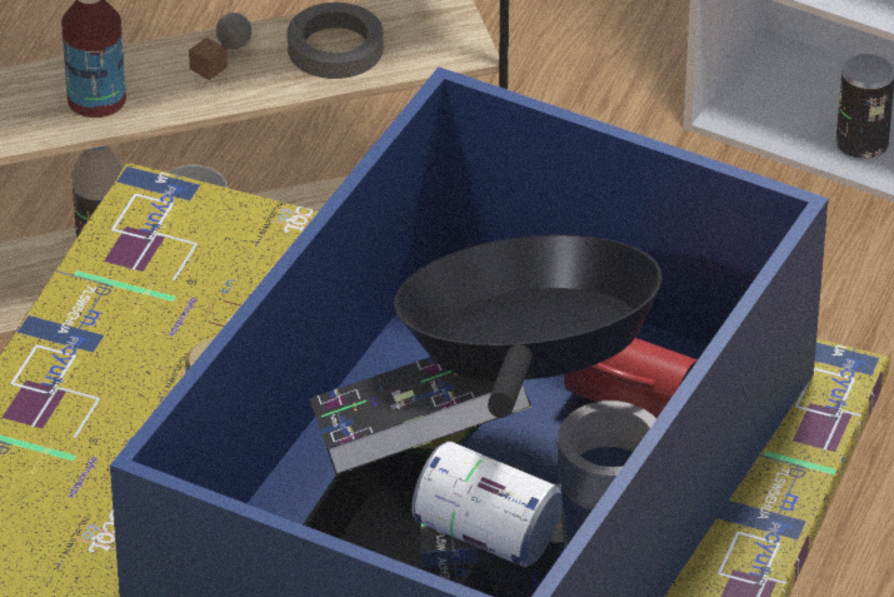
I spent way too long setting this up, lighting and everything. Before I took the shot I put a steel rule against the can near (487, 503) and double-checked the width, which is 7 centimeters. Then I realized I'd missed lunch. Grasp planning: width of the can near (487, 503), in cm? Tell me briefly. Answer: 7 centimeters, going by the figure you gave.
